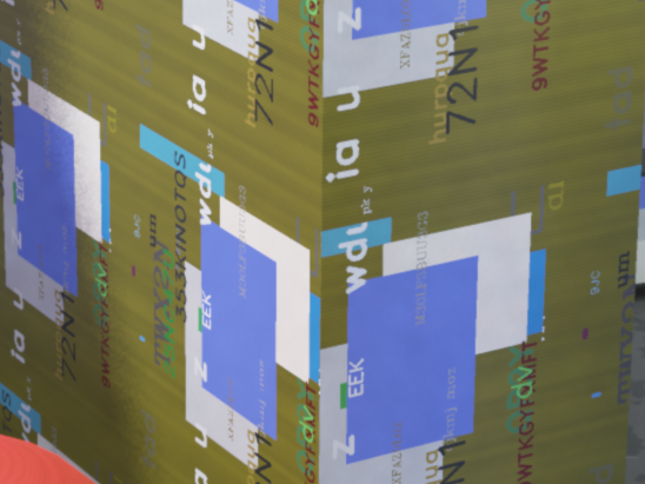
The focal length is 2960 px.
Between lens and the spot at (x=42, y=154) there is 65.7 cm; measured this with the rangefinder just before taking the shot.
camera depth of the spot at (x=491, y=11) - 56 cm
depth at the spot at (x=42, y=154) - 65.7 cm
